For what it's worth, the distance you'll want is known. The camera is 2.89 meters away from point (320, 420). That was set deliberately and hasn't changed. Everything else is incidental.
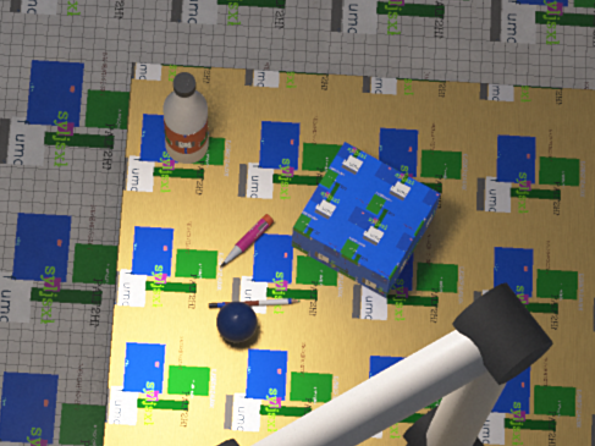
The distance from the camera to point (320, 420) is 2.89 meters.
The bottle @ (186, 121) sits 3.38 meters from the camera.
